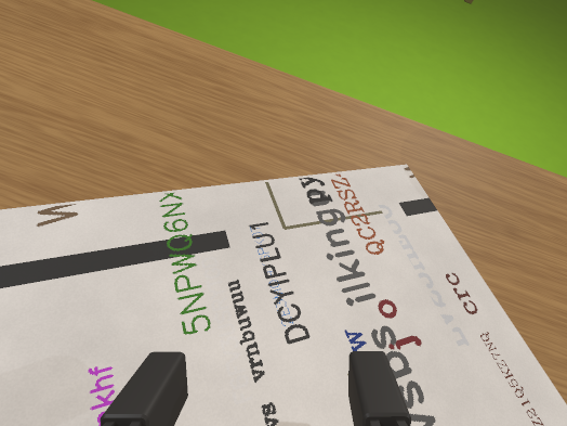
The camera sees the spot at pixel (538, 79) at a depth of 1.972 metres.
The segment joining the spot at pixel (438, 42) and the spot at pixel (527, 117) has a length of 0.638 metres.
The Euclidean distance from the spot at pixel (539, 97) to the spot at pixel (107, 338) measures 2.286 metres.
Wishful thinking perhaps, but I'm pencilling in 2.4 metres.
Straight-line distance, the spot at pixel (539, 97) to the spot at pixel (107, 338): 2.286 metres.
